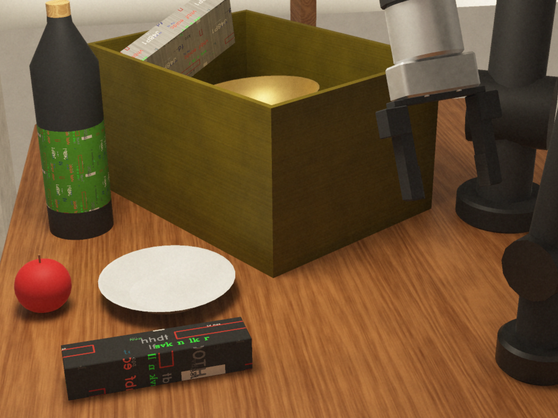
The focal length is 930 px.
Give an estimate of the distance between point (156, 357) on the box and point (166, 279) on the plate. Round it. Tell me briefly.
approx 22 centimetres
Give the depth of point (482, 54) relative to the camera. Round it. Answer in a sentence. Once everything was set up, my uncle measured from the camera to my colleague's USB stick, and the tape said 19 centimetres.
The camera is 486 centimetres from point (482, 54).
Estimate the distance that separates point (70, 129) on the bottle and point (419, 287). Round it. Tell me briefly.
Roughly 48 centimetres.
